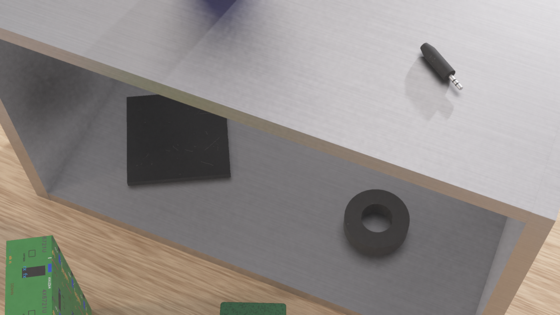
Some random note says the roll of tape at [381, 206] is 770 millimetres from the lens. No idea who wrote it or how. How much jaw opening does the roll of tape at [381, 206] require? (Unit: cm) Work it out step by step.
Distance ~ 92.6 cm
Edges: (344, 217), (408, 227)
Size in pixels = sqrt((408 - 344)**2 + (227 - 217)**2) = 65 px
Focal length ~ 920 px
Physical size = distance * size in pixels / focal length = 92.6 * 65 / 920 = 6.5 cm
